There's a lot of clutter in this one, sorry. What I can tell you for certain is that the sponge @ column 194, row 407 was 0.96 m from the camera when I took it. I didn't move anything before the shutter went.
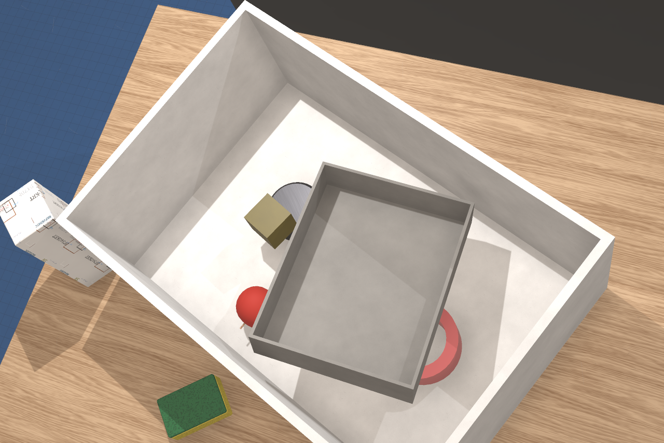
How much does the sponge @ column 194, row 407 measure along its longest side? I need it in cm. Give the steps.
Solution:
Depth ≈ 96.0 cm (given)
Opposite edges: (163, 421), (224, 392)
Size in pixels = √((224 - 163)² + (421 - 392)²) = 68 px
Focal length ≈ 940 px
Actual size = depth × size in pixels / focal length = 96.0 × 68 / 940 = 6.9 cm
